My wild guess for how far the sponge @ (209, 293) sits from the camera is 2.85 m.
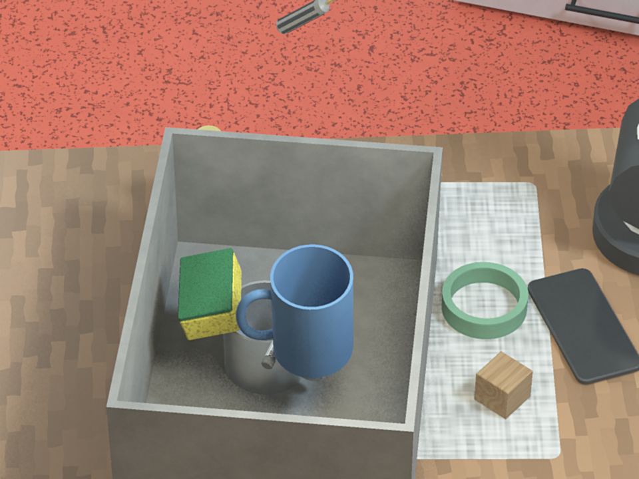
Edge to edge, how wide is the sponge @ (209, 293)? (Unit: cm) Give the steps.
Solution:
Depth ≈ 274.1 cm
Edge pixels: (179, 292), (240, 295)
Apparent size = √((240 - 179)² + (295 - 292)²) = 61 px
Focal length ≈ 2620 px
True size = depth × apparent size / focal length = 274.1 × 61 / 2620 = 6.4 cm
